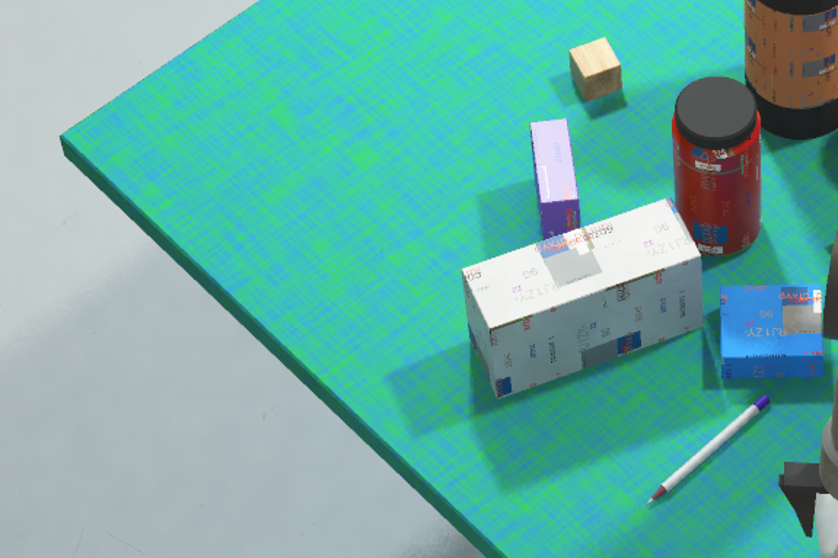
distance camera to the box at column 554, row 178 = 2.7m
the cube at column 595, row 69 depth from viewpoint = 2.81m
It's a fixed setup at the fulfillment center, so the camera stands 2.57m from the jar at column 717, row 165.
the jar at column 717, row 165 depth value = 2.57m
